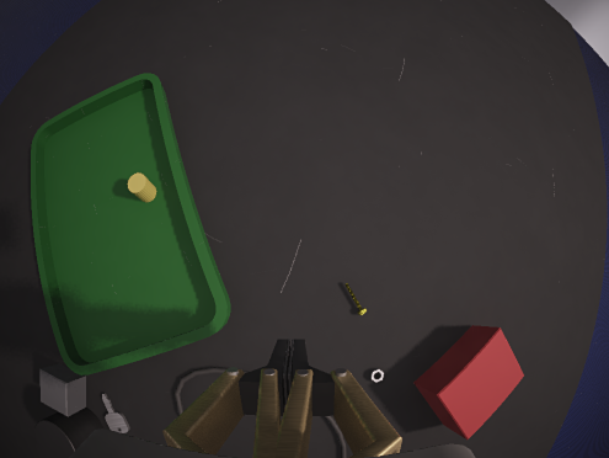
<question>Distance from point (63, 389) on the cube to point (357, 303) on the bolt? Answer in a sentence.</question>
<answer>My estimate is 0.247 m.</answer>
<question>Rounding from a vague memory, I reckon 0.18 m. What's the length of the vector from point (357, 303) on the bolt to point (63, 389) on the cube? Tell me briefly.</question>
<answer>Roughly 0.247 m in a straight line.</answer>
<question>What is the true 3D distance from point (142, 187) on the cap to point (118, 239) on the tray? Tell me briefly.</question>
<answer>approx 0.052 m</answer>
